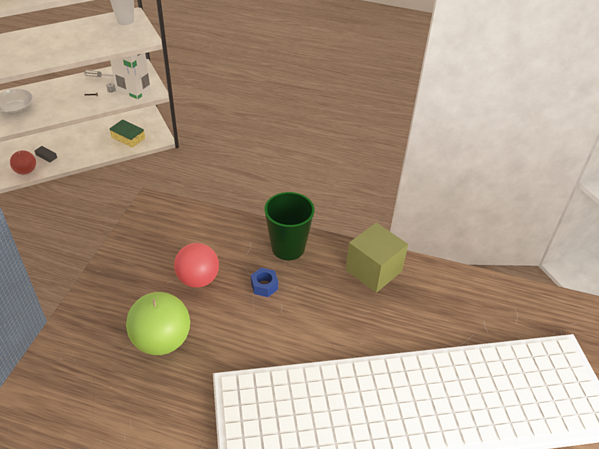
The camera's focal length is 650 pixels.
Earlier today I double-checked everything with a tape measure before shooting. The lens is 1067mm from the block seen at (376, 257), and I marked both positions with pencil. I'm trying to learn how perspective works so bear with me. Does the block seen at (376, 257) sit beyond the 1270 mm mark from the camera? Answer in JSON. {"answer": false}
